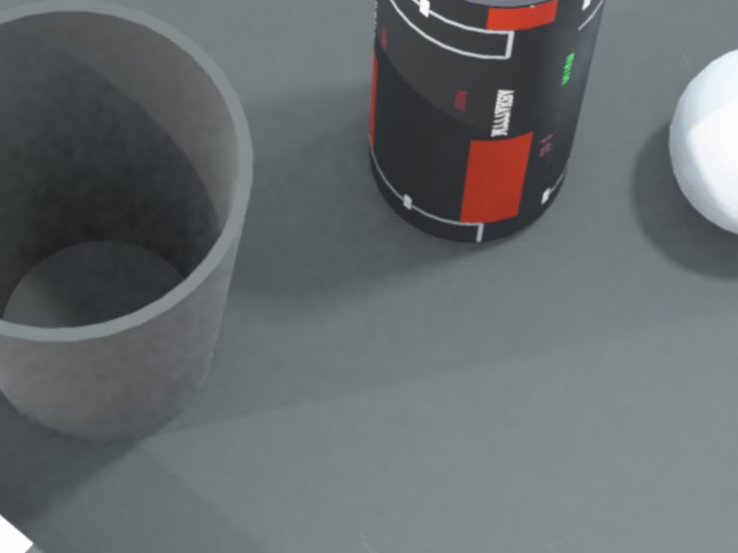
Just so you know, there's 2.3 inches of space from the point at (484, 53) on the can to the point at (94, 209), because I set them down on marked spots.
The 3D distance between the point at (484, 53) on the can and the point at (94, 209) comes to 2.3 inches.
